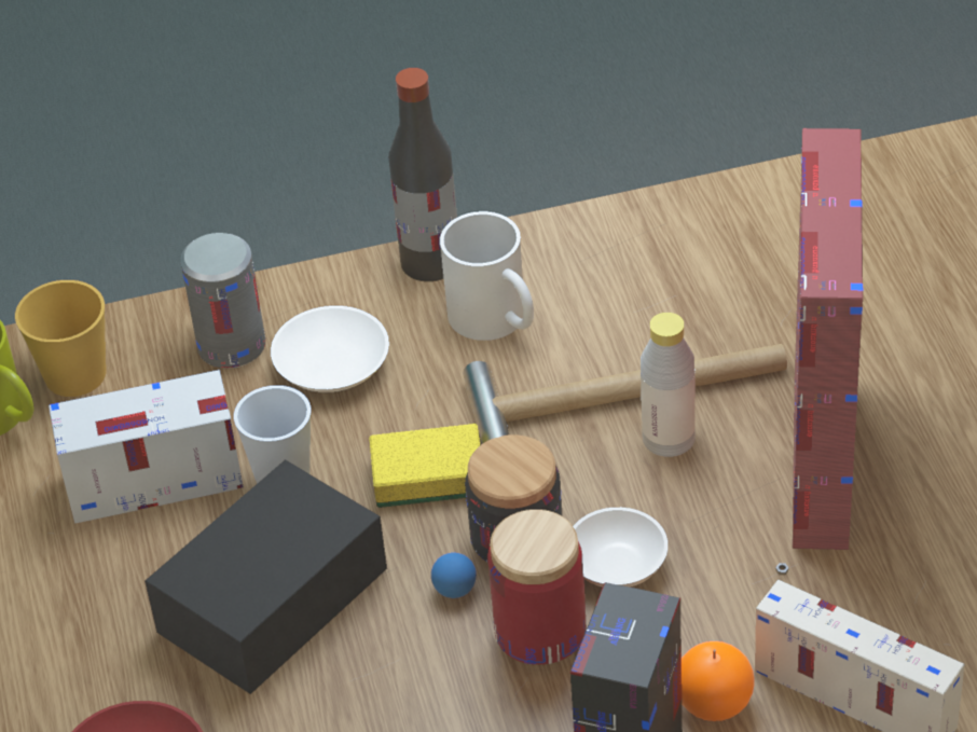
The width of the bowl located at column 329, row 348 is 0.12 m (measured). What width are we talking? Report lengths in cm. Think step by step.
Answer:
Real span ≈ 12.0 cm (your figure)
No estimate is needed, so the answer is 12.0 cm.
